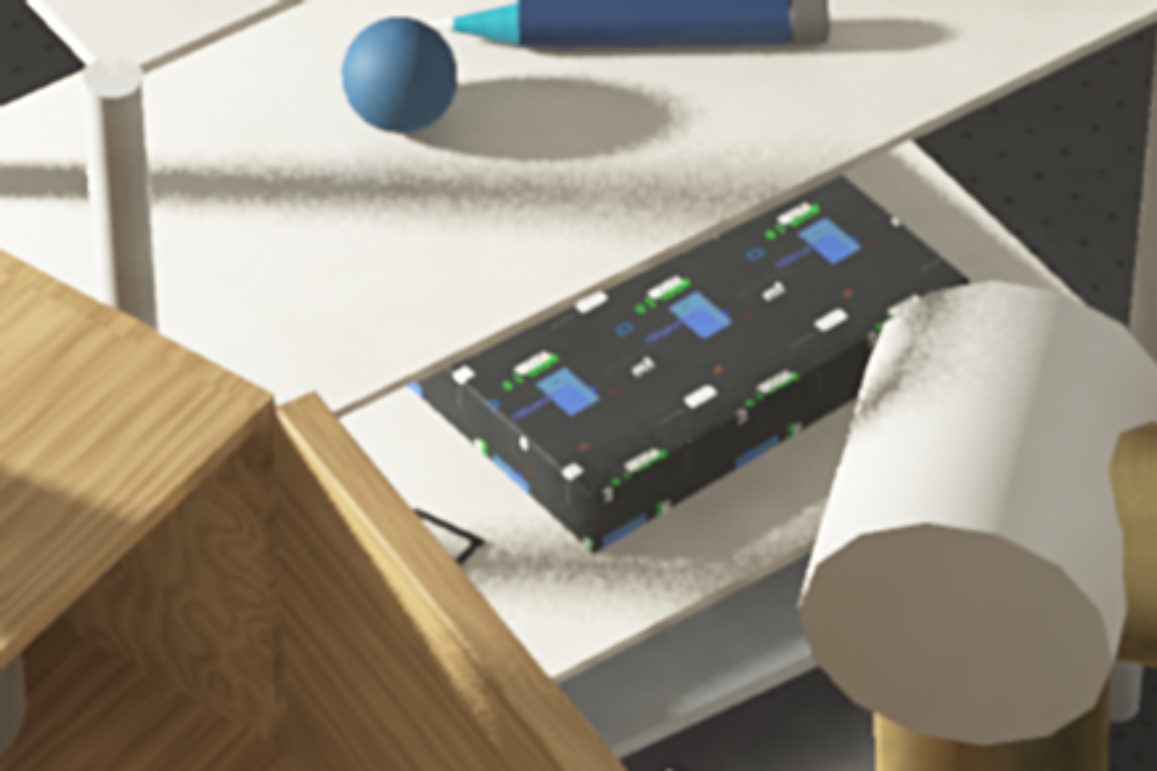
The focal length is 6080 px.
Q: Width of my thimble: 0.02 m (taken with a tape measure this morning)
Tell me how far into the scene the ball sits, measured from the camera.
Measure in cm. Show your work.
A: True size ≈ 3.8 cm
Edge pixels: (342, 75), (456, 75)
Size in the image = 456 - 342 = 114 px
Distance = focal length · true size / size in the image = 6080 · 3.8 / 114 = 202.7 cm
